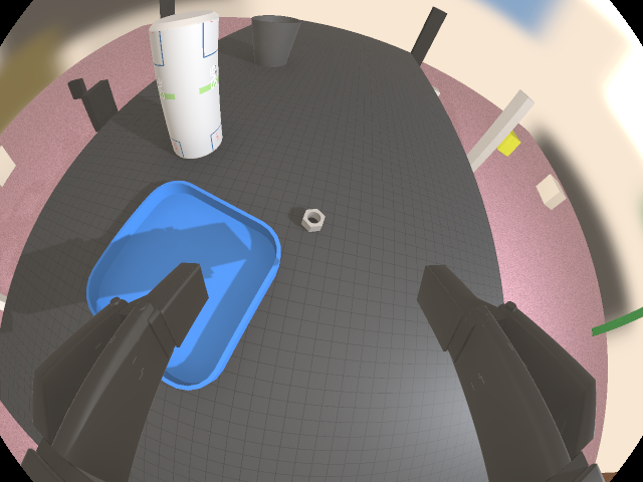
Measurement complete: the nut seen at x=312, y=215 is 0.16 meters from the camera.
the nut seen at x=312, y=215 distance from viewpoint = 0.16 meters.
